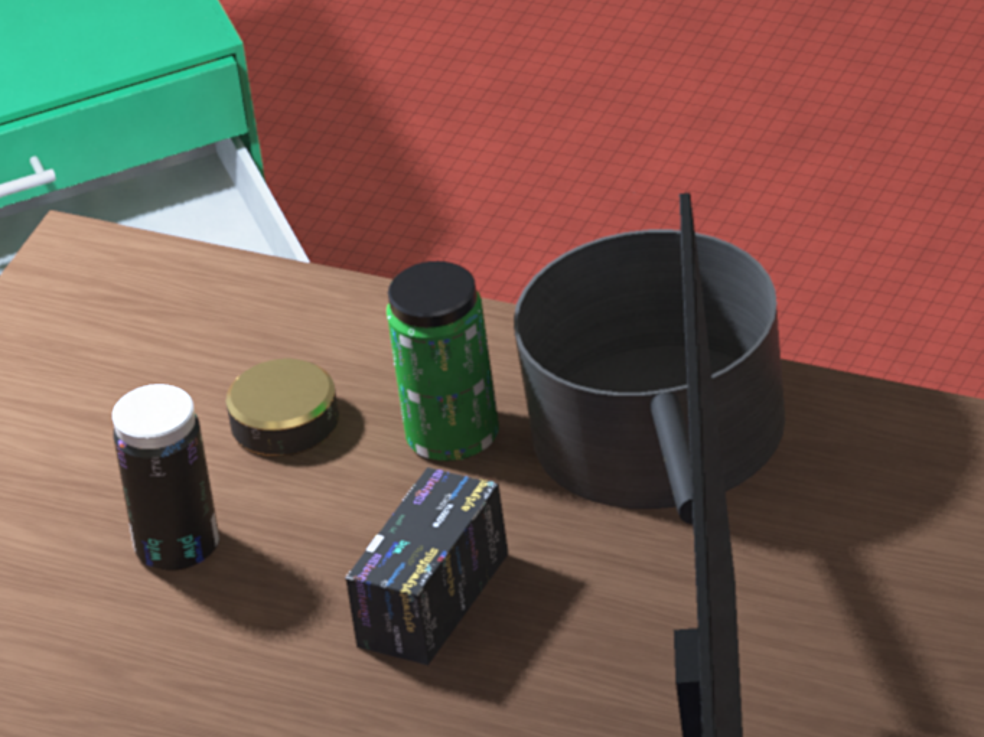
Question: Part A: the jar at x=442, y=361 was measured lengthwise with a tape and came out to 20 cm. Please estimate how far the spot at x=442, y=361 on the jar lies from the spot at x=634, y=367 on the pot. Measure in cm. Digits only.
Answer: 25

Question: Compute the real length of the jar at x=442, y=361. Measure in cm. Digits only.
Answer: 20

